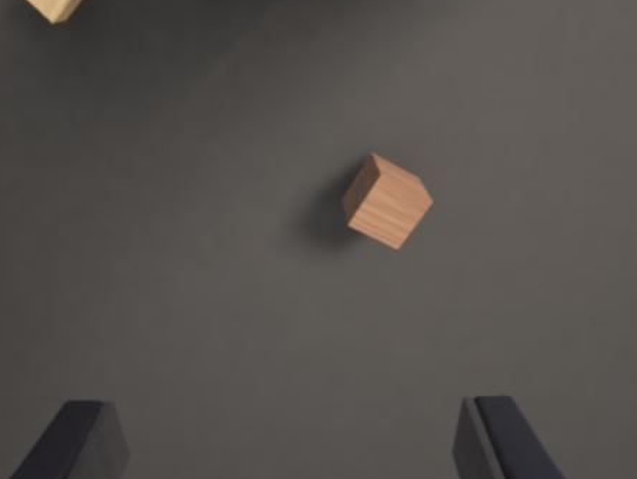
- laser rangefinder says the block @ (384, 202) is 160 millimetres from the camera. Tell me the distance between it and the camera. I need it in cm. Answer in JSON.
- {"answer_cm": 16}
